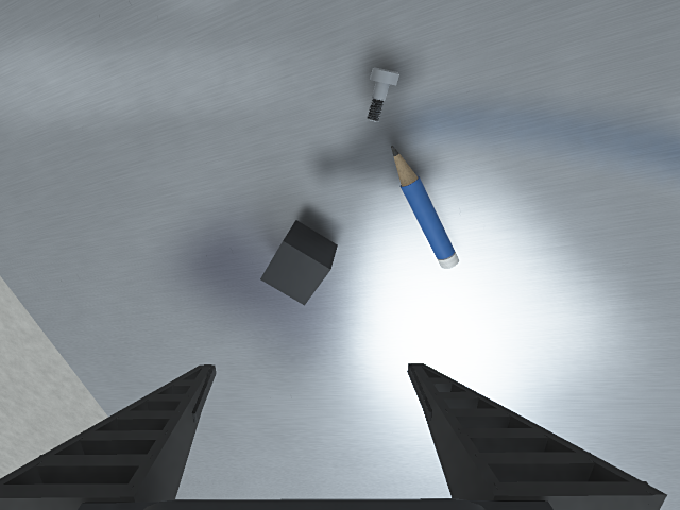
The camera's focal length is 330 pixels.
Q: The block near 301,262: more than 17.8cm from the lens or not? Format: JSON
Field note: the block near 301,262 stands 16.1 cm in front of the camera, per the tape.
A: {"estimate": false}
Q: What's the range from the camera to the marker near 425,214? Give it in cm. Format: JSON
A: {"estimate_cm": 16.1}
